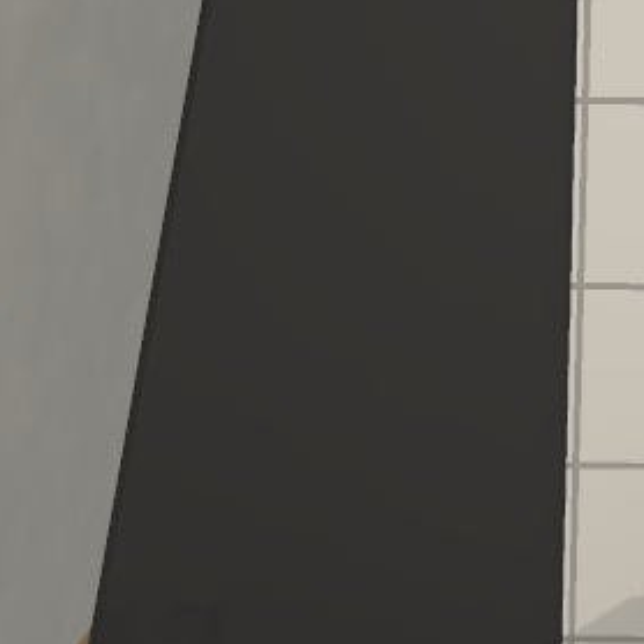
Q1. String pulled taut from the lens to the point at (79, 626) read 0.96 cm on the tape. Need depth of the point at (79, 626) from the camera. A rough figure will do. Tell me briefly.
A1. Roughly 0.96 m. The 0.96 cm figure must have the wrong number or unit.

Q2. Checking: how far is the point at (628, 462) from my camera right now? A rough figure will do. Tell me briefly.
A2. 0.16 m from the camera.

